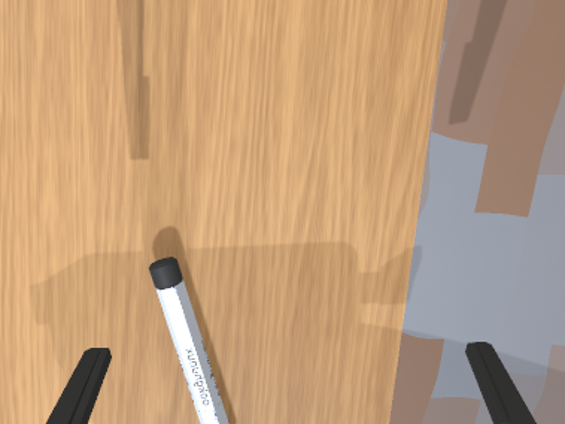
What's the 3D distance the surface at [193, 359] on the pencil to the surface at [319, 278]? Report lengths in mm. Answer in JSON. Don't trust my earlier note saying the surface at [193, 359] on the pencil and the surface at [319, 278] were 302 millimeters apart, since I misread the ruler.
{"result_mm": 56}
